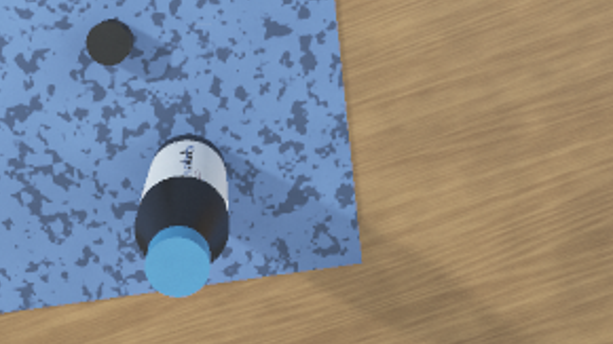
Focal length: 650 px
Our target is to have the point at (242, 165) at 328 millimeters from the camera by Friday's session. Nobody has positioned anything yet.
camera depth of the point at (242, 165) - 431 millimeters
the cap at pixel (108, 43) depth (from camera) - 375 millimeters
